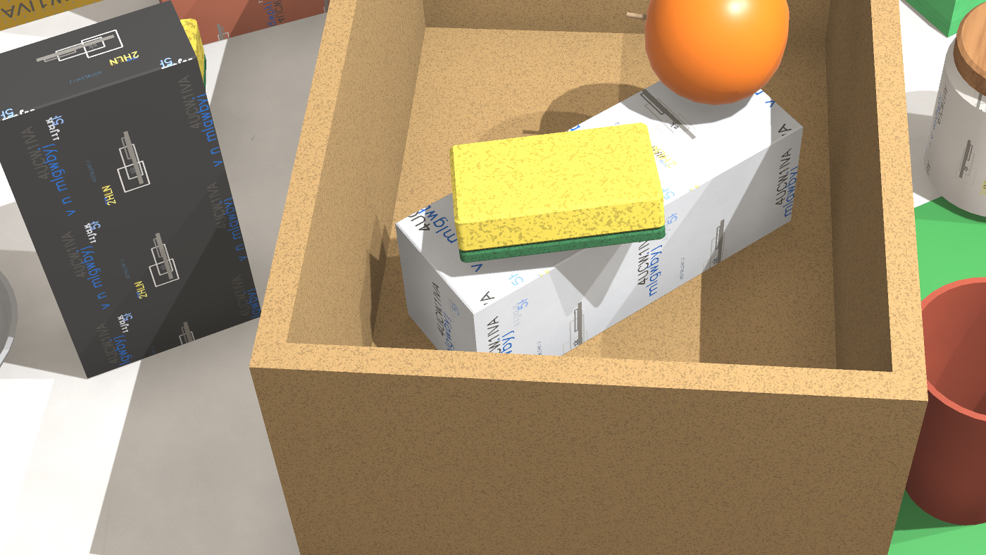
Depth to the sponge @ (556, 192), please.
796mm
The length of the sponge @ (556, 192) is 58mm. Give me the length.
58mm
